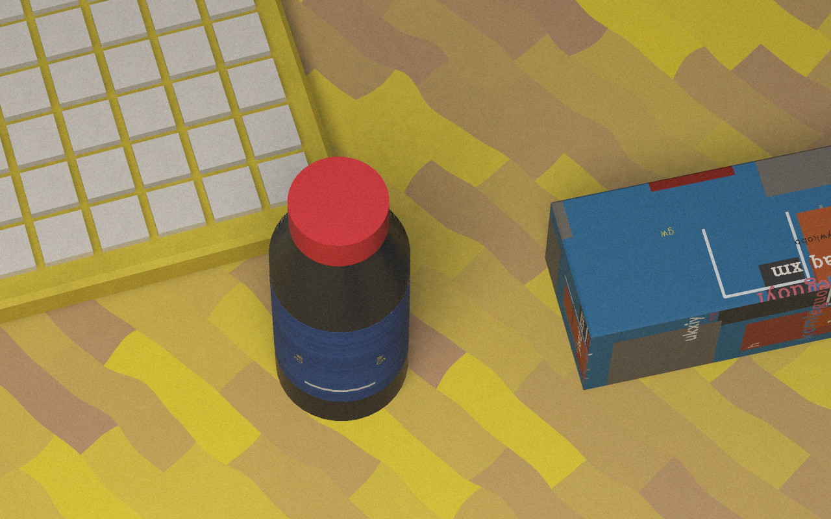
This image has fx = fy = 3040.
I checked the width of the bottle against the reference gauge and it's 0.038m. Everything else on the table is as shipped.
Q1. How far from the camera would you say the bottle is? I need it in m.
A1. 0.812

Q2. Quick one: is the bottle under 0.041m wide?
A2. Yes.

